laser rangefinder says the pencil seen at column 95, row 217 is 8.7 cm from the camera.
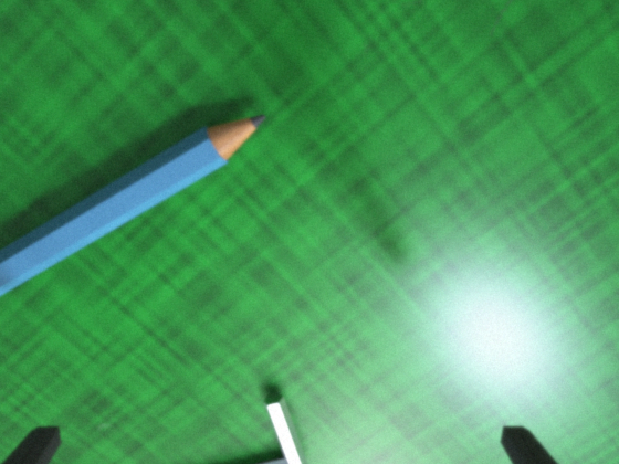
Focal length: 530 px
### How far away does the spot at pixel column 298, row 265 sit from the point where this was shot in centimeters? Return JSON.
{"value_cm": 9.8}

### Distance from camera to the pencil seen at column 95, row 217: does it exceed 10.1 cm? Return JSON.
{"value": false}

